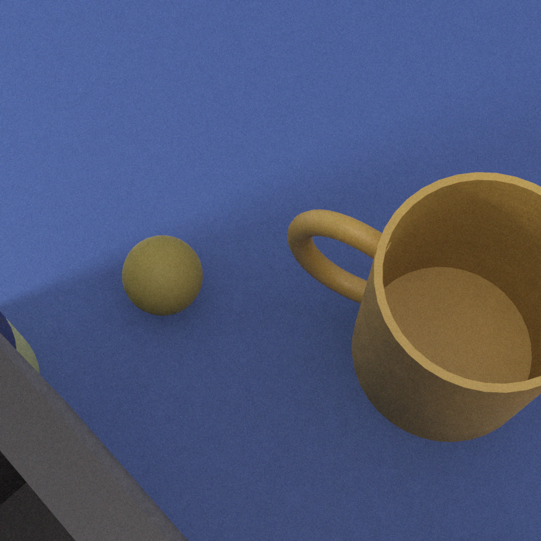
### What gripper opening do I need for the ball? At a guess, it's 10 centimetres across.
Something like 3.4 centimetres.

